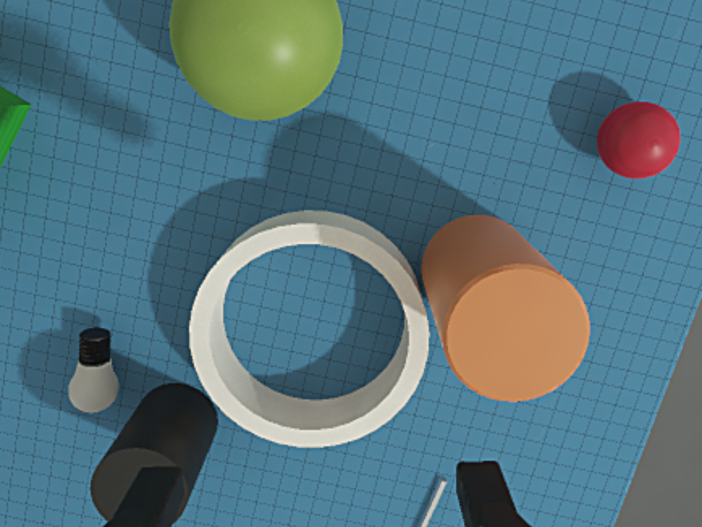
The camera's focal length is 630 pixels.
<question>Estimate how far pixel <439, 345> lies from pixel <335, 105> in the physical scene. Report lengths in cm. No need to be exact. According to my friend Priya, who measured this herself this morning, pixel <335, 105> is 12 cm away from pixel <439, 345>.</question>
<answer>12 cm</answer>
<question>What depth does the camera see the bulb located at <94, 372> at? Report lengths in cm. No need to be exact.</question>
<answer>29 cm</answer>
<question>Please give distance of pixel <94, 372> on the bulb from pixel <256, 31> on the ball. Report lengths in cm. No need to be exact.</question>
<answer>17 cm</answer>
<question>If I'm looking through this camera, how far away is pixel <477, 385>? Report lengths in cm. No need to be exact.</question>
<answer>22 cm</answer>
